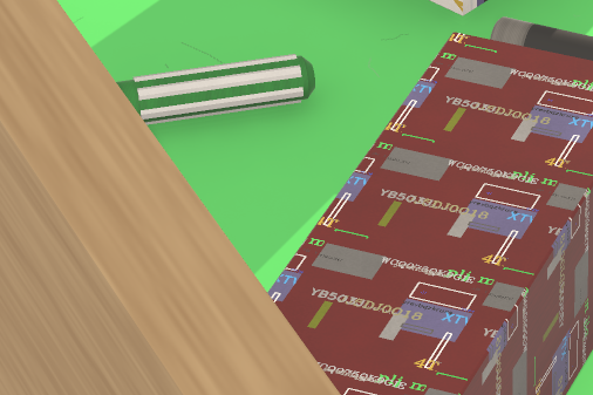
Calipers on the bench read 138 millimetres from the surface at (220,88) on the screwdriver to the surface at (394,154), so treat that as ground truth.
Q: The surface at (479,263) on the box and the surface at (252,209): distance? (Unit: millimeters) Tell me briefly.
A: It comes to 152 millimetres.
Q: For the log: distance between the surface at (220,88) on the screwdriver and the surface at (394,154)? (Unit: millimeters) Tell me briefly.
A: I get 138 millimetres.
